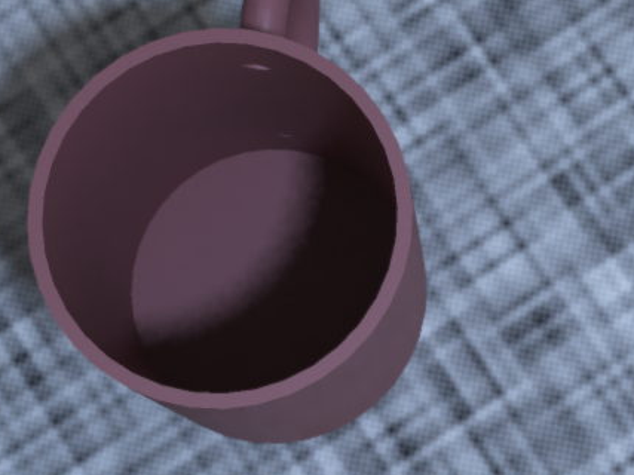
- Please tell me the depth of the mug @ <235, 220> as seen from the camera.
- 524 mm
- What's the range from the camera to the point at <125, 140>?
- 460 mm
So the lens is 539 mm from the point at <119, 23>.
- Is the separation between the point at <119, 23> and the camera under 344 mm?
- no
